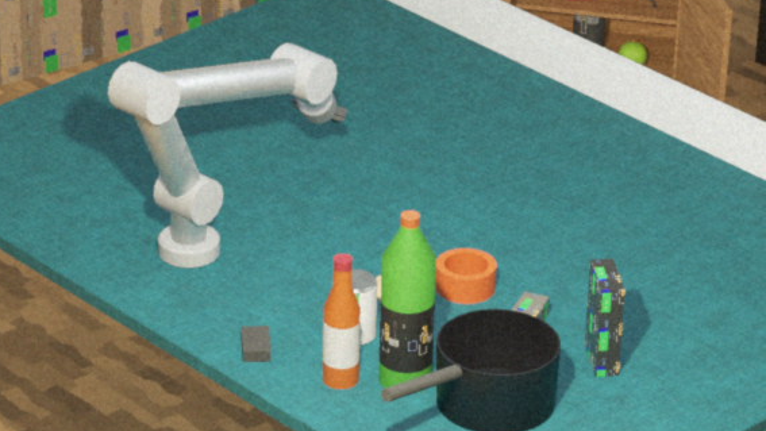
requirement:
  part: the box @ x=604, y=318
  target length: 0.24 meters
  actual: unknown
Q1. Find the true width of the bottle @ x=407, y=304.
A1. 0.08 meters

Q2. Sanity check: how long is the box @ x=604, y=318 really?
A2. 0.19 meters

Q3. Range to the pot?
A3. 5.13 meters

